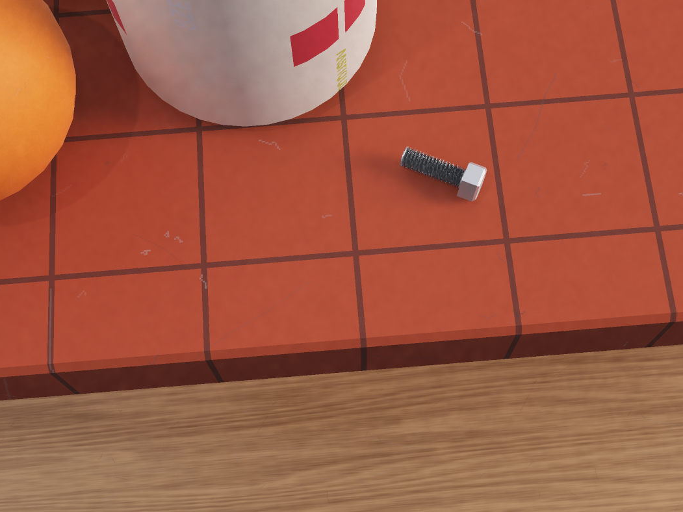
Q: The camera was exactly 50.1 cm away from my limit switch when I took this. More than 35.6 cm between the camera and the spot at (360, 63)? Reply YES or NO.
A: NO
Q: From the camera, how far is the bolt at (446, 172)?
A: 28 cm
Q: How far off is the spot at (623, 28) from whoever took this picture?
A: 30.1 cm
